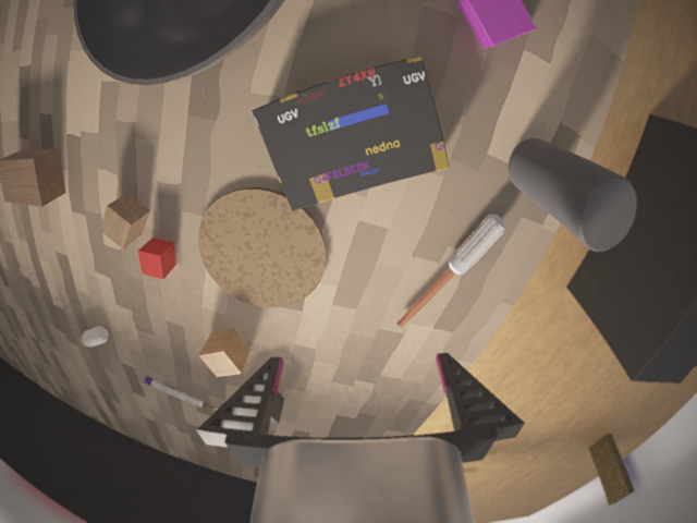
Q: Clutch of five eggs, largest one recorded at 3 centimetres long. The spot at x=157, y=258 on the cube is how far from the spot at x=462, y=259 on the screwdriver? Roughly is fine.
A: 22 centimetres
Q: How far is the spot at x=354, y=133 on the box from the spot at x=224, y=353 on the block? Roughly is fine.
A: 20 centimetres
